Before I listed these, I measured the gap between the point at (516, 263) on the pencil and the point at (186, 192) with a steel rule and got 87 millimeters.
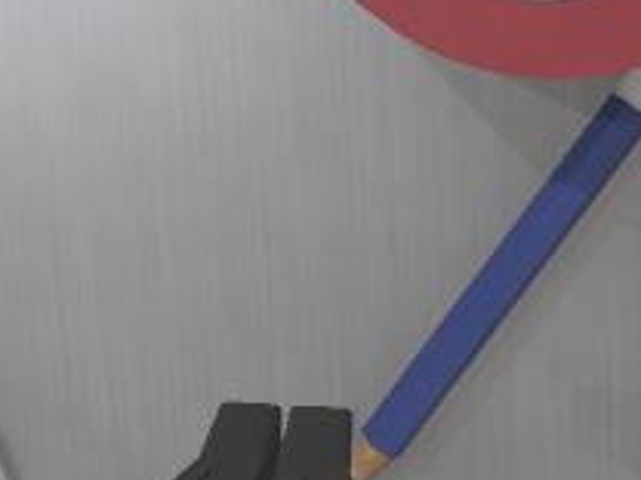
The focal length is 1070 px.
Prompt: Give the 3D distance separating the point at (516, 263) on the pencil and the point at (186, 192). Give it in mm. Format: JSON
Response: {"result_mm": 87}

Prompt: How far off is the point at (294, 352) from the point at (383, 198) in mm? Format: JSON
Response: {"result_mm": 48}

